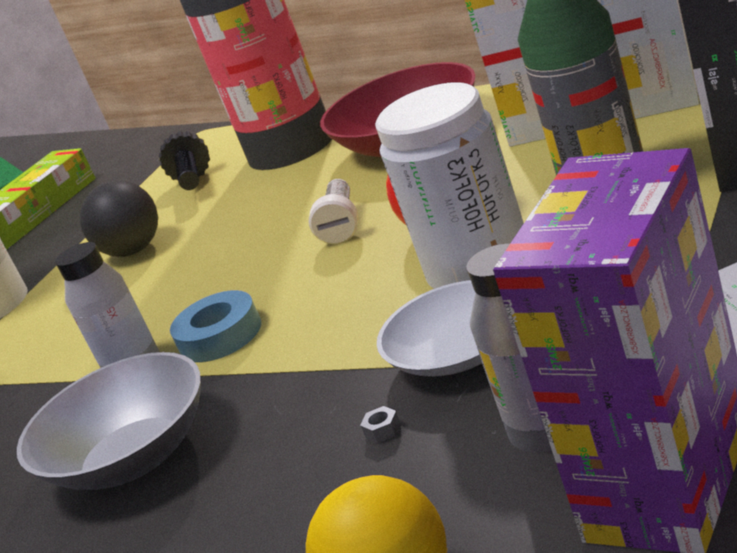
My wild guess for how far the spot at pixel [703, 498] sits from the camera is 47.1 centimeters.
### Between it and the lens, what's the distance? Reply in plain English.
The depth at the spot at pixel [703, 498] is 53.9 centimeters.

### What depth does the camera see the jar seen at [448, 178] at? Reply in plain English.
In camera coordinates, the jar seen at [448, 178] has a depth of 75.8 centimeters.

